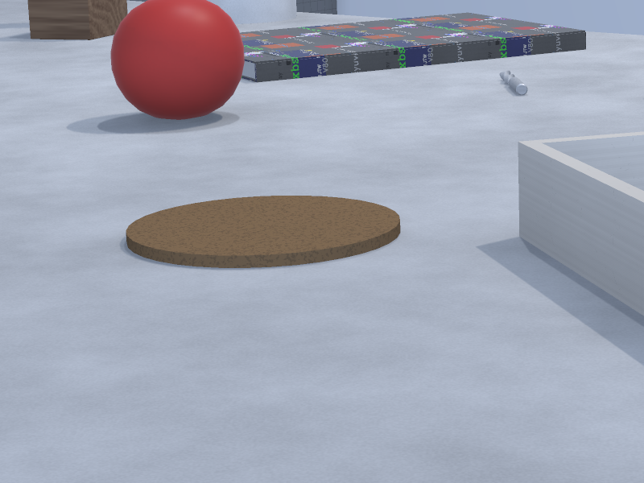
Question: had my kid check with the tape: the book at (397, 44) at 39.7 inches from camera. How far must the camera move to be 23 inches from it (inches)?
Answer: 16.7 inches

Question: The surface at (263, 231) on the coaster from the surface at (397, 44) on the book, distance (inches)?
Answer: 17.6 inches

